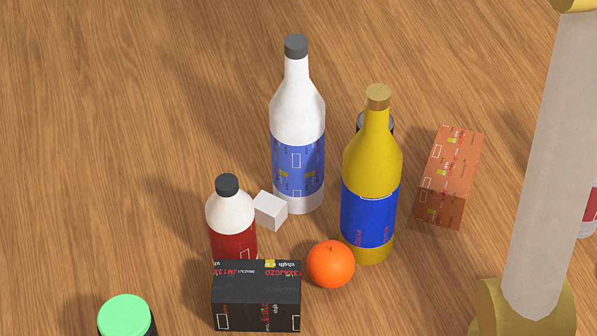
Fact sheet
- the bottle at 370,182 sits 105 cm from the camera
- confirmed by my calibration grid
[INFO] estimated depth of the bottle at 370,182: 105 cm
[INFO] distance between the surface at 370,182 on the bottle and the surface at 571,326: 29 cm
